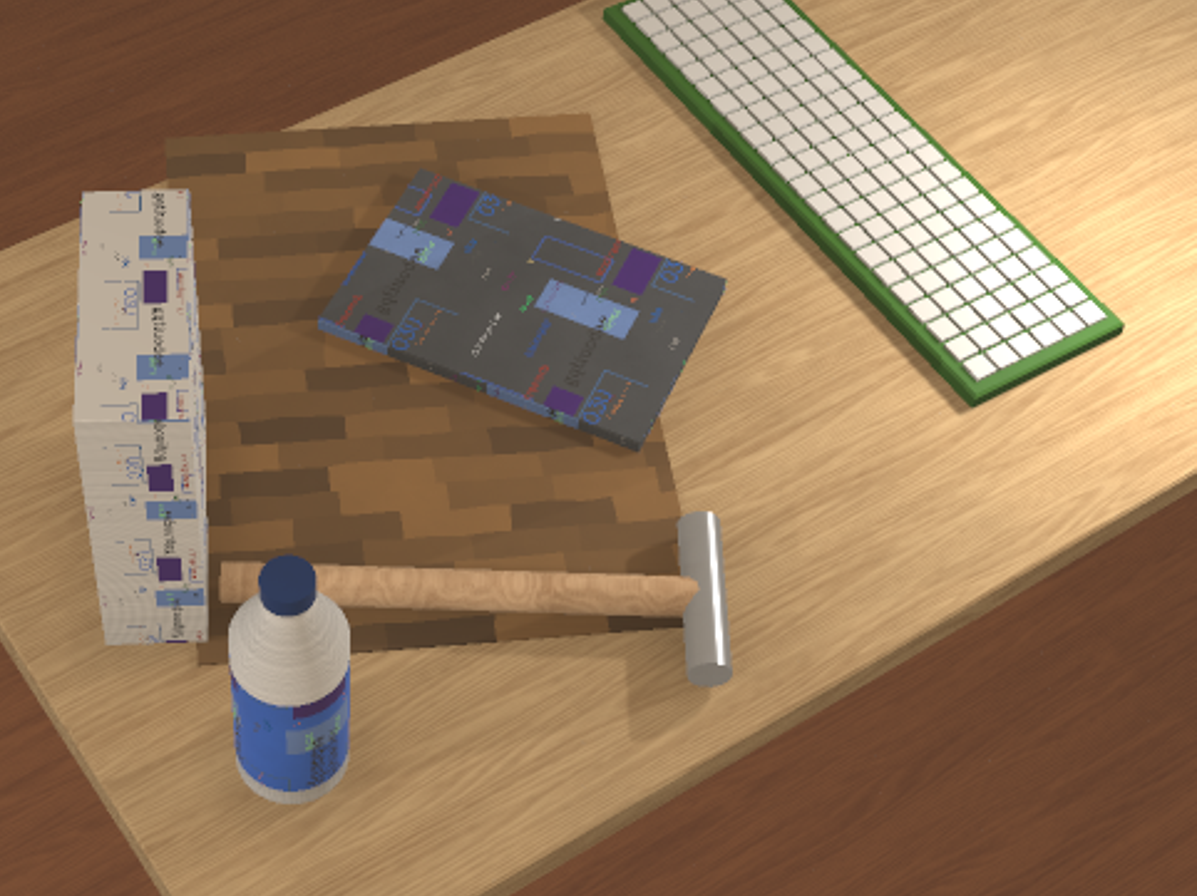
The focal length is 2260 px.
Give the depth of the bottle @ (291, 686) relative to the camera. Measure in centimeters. about 119.1 cm
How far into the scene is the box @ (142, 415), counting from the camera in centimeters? about 118.4 cm
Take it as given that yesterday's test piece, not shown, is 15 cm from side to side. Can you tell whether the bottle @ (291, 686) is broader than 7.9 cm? no
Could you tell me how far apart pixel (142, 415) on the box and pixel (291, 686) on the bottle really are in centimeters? about 16.3 cm
